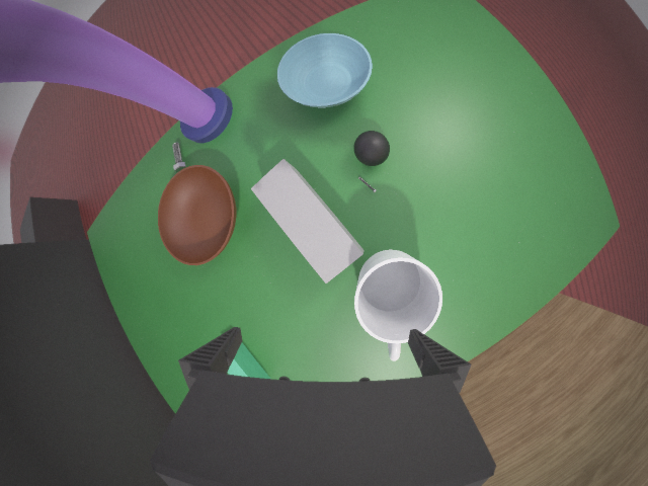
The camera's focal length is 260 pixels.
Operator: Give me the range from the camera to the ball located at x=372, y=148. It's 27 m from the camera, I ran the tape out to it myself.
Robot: Roughly 26.6 cm. The 27 m figure must have the wrong number or unit.
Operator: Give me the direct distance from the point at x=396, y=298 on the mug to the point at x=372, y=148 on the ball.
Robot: Approximately 18 cm
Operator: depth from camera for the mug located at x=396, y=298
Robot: Approximately 30.6 cm
